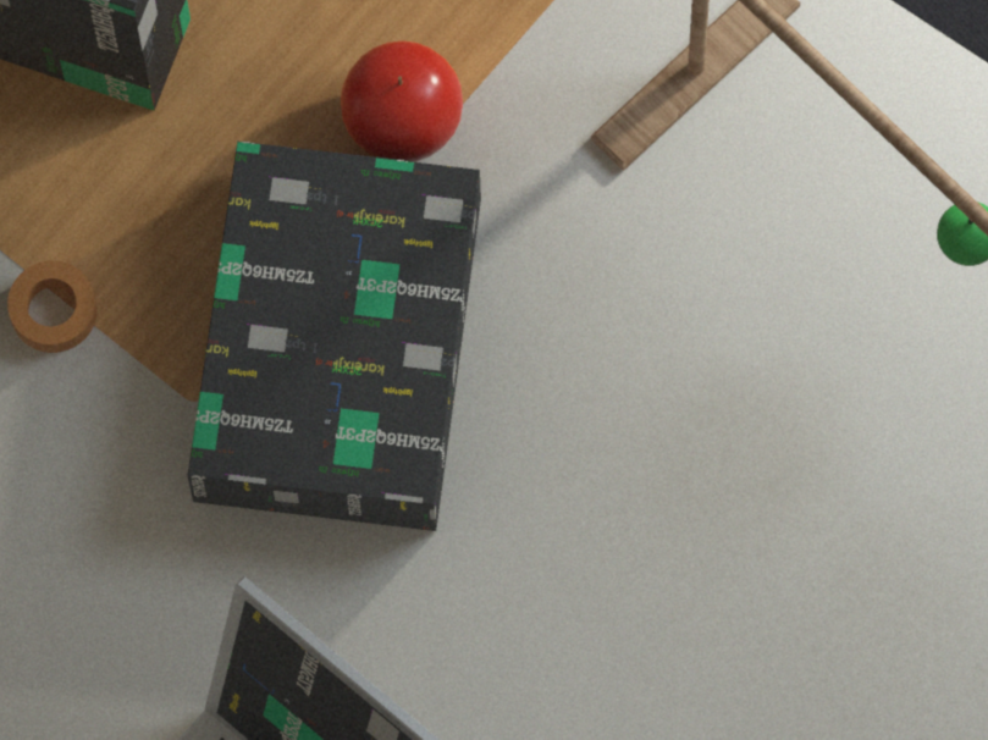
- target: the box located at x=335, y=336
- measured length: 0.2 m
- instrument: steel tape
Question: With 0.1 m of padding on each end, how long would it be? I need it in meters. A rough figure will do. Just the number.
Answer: 0.4

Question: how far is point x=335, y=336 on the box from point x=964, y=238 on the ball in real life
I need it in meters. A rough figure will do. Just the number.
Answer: 0.4

